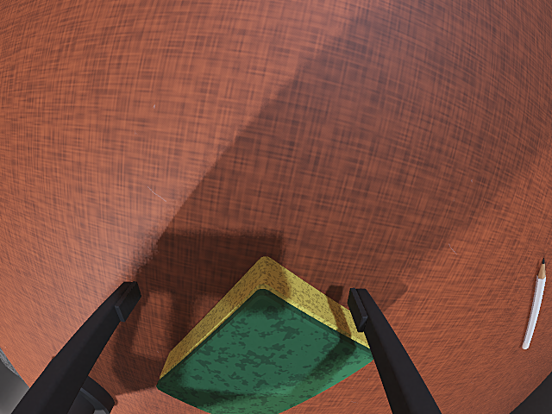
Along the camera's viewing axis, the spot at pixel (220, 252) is 116 millimetres out.
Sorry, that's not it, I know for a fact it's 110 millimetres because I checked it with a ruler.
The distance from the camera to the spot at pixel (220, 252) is 110 millimetres.
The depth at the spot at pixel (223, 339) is 90 millimetres.
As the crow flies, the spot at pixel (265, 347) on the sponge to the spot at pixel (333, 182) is 71 millimetres.
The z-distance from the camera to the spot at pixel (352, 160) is 96 millimetres.
